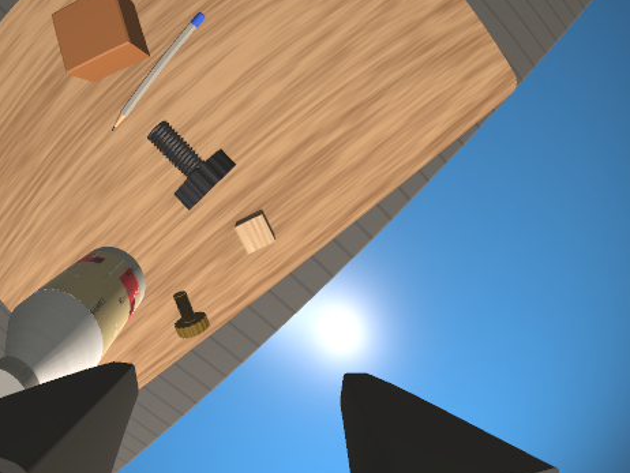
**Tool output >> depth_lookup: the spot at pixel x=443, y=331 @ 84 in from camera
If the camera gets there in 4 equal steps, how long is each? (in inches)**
21 in.

